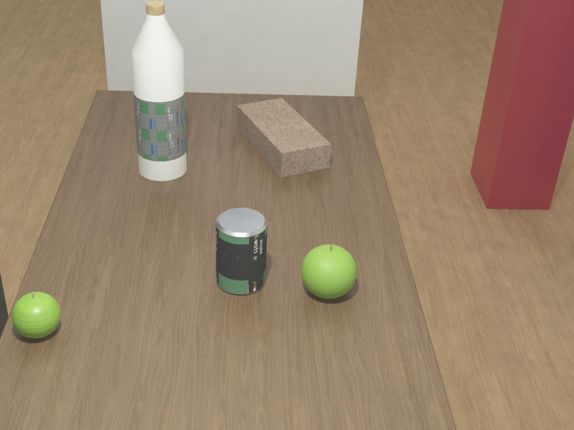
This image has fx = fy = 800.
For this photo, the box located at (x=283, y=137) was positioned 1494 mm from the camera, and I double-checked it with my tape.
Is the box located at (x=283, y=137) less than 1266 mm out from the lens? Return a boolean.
False
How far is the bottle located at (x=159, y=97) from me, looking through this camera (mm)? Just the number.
1354
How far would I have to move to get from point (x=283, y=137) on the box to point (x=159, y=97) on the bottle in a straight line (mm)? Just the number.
258
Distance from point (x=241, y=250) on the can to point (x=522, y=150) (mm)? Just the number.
1673
